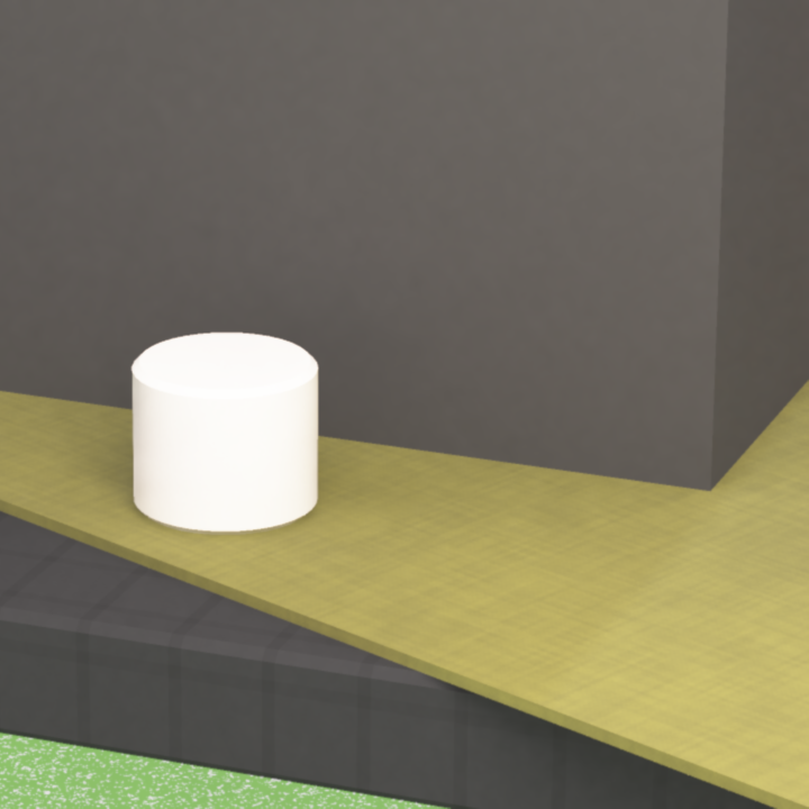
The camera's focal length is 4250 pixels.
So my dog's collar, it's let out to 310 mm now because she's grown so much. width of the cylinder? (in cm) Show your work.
Depth ≈ 86.8 cm
Edges: (133, 433), (317, 433)
Apparent size = 317 - 133 = 184 px
True size = depth * apparent size / focal length = 86.8 * 184 / 4250 = 3.8 cm
